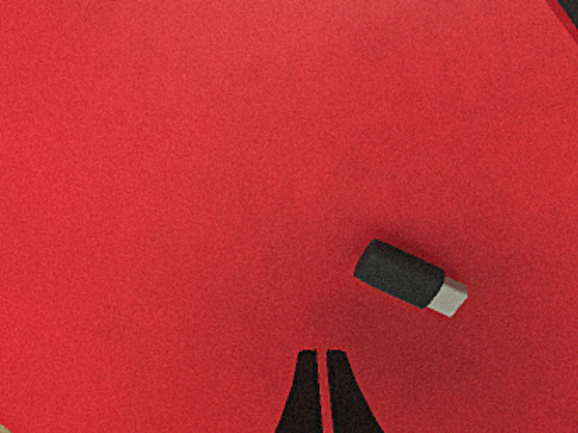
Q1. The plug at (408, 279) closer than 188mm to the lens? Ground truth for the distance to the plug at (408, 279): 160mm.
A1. Yep.

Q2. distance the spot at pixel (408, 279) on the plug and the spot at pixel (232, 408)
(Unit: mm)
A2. 75

